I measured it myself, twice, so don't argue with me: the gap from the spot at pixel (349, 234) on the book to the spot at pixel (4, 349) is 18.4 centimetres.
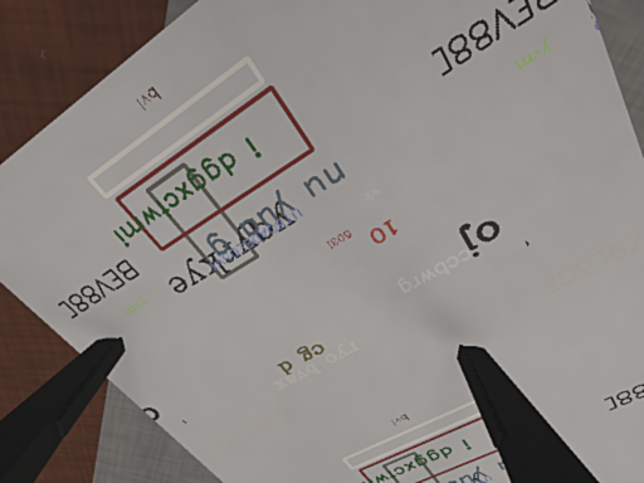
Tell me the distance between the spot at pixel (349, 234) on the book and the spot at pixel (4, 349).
18.4 centimetres.
